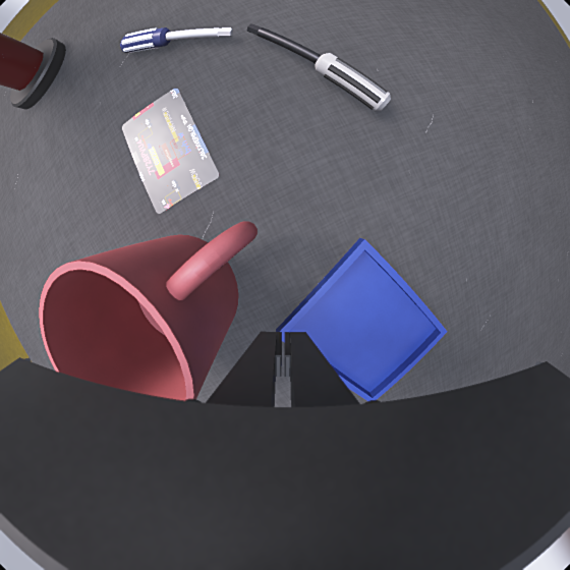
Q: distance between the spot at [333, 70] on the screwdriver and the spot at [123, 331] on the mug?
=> 8.9 inches
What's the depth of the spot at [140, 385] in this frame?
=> 4.9 inches
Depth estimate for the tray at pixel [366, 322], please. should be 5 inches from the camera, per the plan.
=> 7 inches
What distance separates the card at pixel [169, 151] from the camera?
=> 5.7 inches
